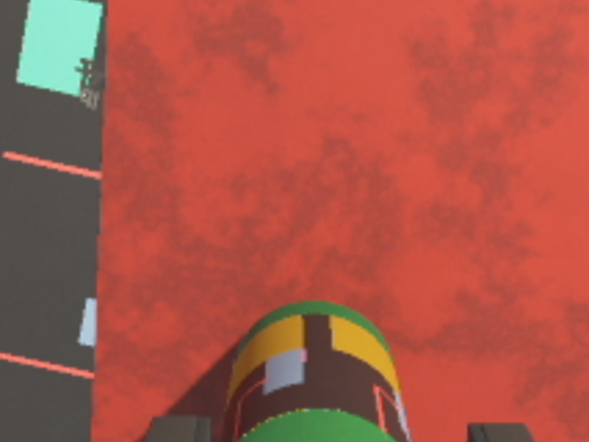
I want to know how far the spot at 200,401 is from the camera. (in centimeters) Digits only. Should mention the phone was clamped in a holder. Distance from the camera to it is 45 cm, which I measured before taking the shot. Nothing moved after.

45

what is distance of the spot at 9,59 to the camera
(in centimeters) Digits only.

41.3

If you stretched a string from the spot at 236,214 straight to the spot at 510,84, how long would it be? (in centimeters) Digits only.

11.8

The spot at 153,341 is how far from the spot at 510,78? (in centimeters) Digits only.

17.7

